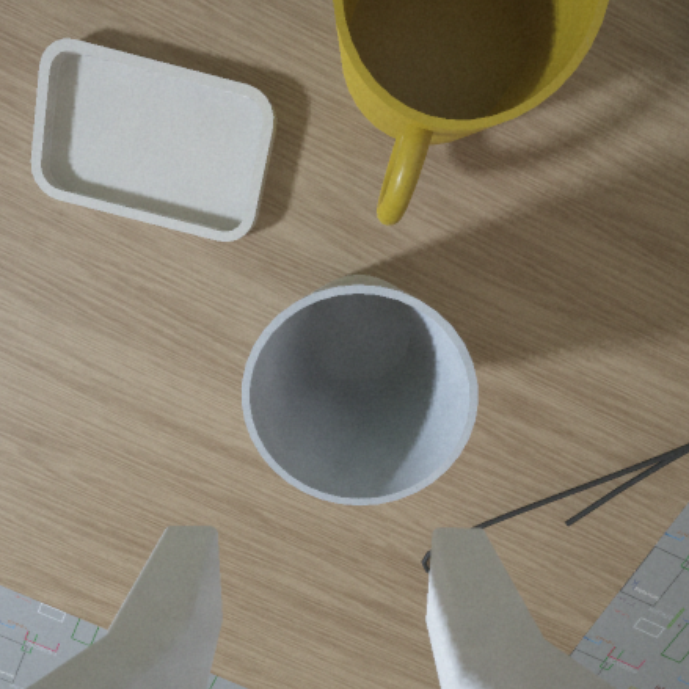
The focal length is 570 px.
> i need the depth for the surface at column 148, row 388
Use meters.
0.318
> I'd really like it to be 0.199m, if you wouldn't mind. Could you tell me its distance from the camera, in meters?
0.318
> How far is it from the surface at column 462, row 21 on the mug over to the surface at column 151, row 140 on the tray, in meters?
0.155
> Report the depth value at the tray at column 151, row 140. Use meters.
0.278
